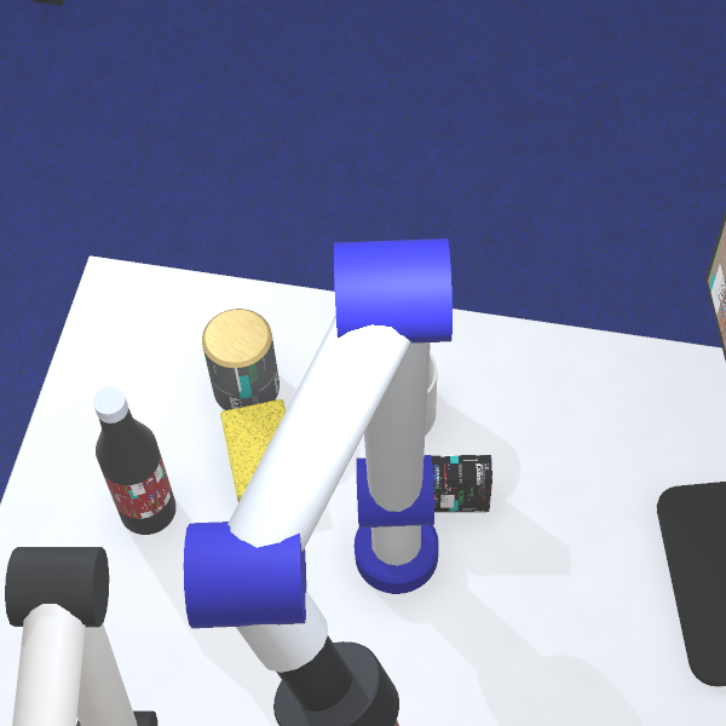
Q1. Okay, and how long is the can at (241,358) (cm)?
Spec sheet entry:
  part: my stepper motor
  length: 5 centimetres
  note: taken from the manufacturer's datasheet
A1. around 11 centimetres

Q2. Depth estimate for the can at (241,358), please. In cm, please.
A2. The camera is 152 centimetres from the can at (241,358).

